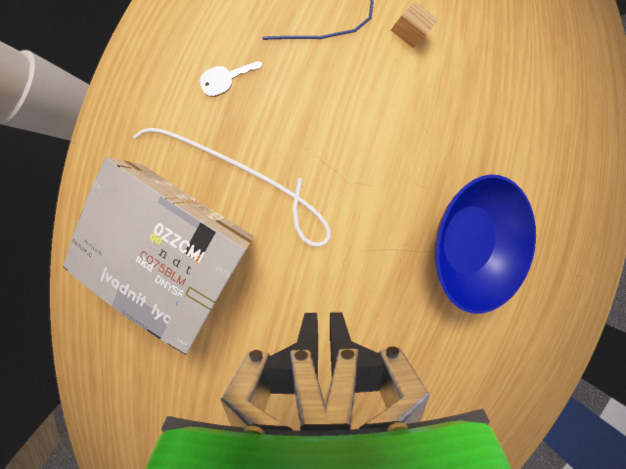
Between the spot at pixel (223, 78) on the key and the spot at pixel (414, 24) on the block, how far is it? Roughly 17.7cm in a straight line.
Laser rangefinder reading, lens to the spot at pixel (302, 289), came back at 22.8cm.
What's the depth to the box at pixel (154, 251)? That's 15.4cm.
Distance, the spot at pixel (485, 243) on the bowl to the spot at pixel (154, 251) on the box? Straight line: 27.4cm.
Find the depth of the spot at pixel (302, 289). It's 22.8cm away.
